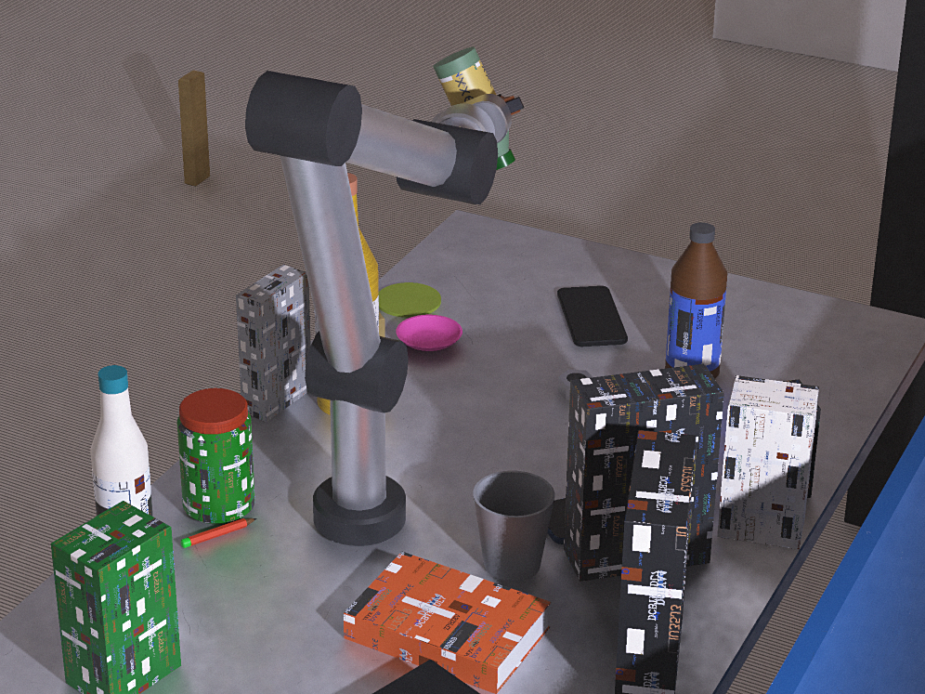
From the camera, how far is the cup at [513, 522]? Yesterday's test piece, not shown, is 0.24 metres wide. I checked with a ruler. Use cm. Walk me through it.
Physical span ≈ 11.5 cm
Endpoints: (510, 471), (526, 578)
Span in the image = √((526 − 510)² + (578 − 471)²) = 108 px
Focal length ≈ 2060 px
Distance from the camera = focal length × physical span / span in the image = 2060 × 11.5 / 108 = 219.4 cm
